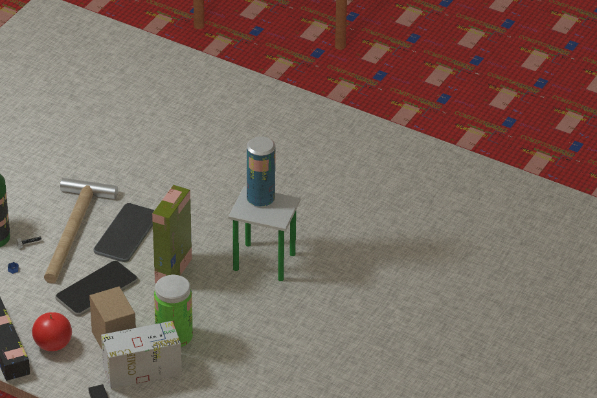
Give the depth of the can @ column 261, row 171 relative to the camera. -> Around 14 ft.
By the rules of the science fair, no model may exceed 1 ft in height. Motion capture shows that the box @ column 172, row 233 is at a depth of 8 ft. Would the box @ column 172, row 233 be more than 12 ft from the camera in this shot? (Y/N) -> N
